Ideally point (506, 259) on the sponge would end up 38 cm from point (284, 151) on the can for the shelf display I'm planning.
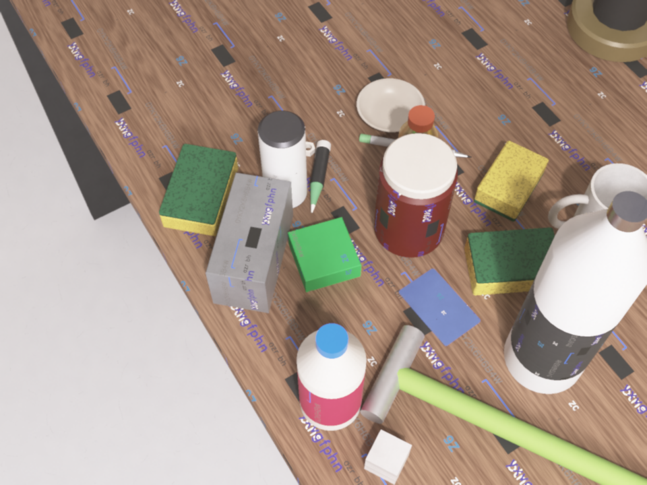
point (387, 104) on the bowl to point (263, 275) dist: 34 cm
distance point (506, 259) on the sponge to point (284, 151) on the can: 28 cm
